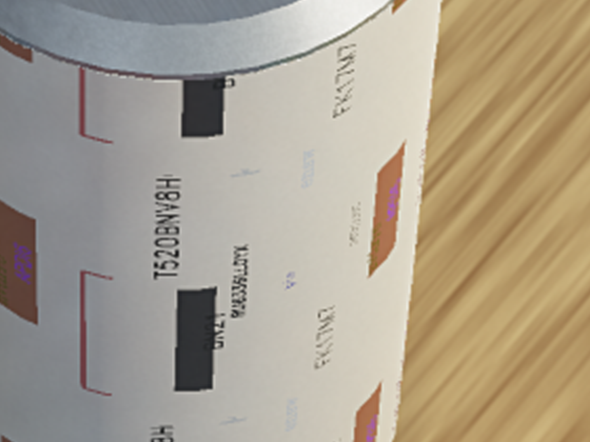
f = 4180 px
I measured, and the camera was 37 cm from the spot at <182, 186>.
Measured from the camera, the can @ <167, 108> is 36 cm away.
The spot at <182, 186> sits 37 cm from the camera.
